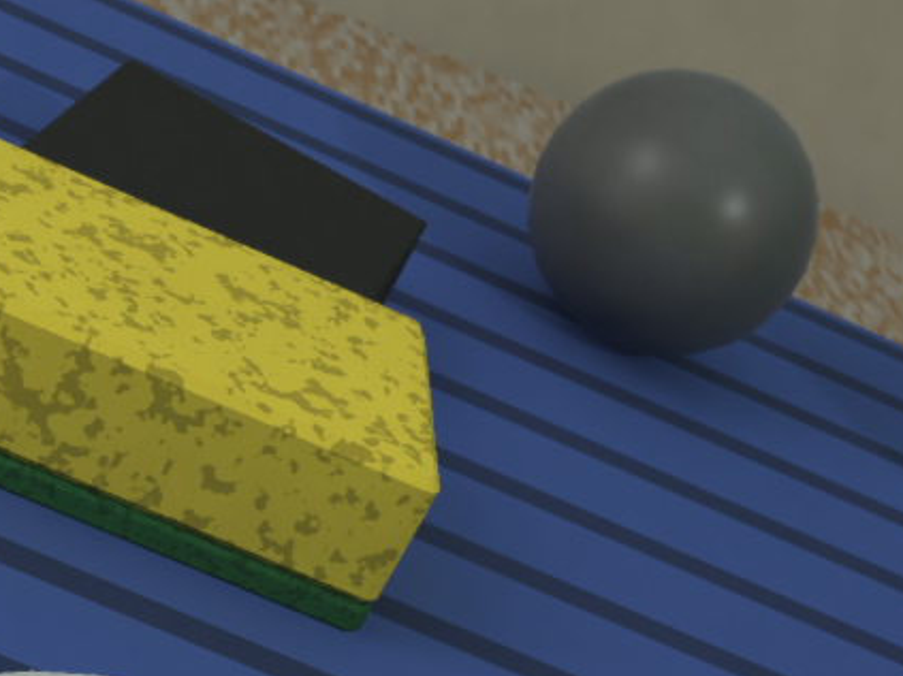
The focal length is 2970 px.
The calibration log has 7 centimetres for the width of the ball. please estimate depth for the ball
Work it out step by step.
Physical size = 7.0 cm, as given
Endpoints: (570, 314), (775, 108)
Apparent size = √((775 − 570)² + (314 − 108)²) = 291 px
Distance = focal length × physical size ÷ apparent size = 2970 × 7.0 ÷ 291 = 71.4 cm
